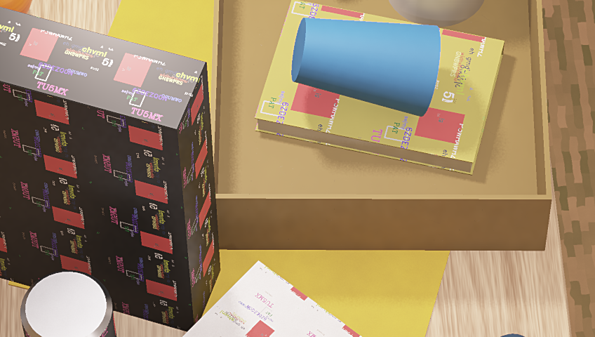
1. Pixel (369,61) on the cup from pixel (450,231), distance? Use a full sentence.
The distance from pixel (369,61) on the cup to pixel (450,231) is 0.15 m.
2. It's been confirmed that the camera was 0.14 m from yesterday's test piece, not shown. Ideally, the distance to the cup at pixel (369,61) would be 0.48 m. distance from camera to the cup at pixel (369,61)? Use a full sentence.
The cup at pixel (369,61) is at a depth of 2 m.
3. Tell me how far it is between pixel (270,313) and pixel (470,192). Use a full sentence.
The 3D distance between pixel (270,313) and pixel (470,192) comes to 0.2 m.
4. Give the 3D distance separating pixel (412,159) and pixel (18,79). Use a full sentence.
A string stretched from pixel (412,159) to pixel (18,79) would measure 0.41 m.
